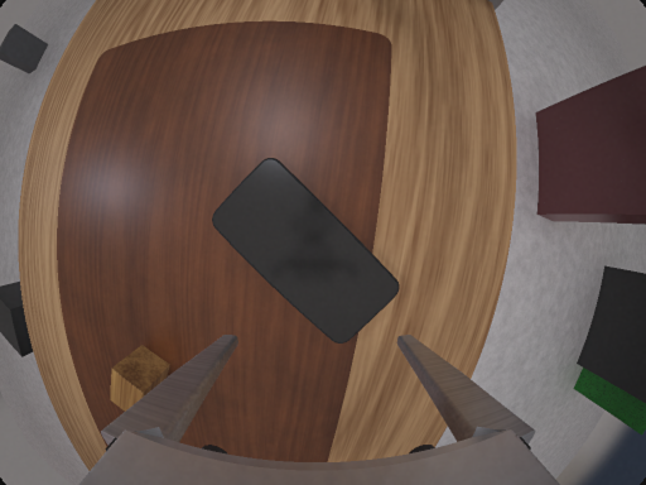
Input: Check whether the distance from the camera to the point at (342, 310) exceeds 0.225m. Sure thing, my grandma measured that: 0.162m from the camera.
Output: No.
